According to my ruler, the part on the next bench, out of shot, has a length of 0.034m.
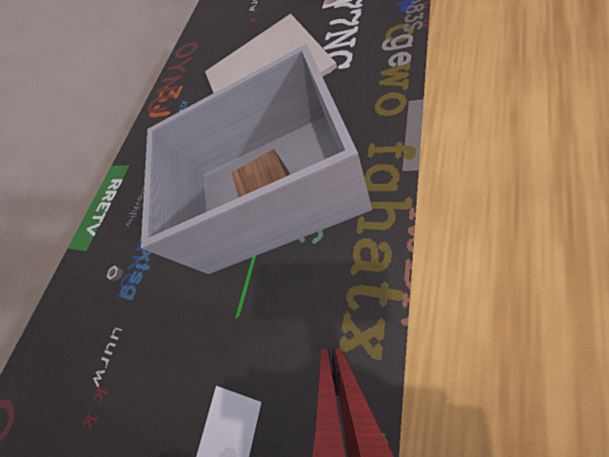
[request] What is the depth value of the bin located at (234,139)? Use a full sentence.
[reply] The range from the camera to the bin located at (234,139) is 0.199m.
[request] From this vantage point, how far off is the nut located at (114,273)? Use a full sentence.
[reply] The distance between the lens and the nut located at (114,273) is 0.213m.
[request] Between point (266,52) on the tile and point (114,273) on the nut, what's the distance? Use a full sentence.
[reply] Taking depth into account, point (266,52) on the tile and point (114,273) on the nut are 0.237m apart.
